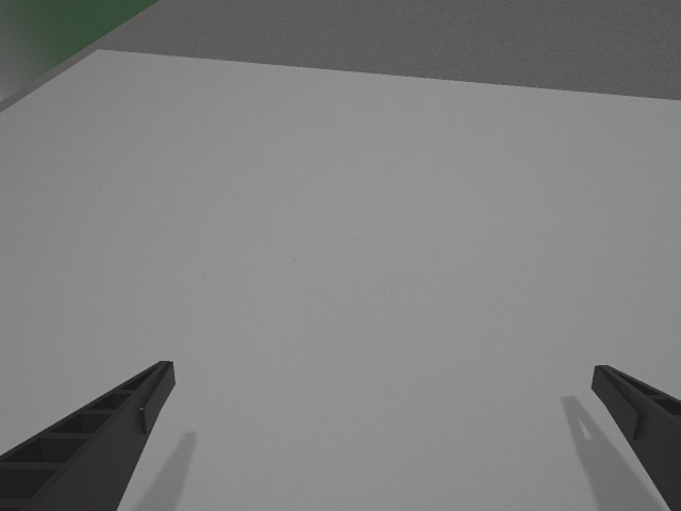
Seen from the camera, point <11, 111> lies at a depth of 48.5 centimetres.
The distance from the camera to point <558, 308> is 16.1 centimetres.
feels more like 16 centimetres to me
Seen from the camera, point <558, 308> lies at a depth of 16.1 centimetres.
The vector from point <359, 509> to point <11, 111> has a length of 51.1 centimetres.
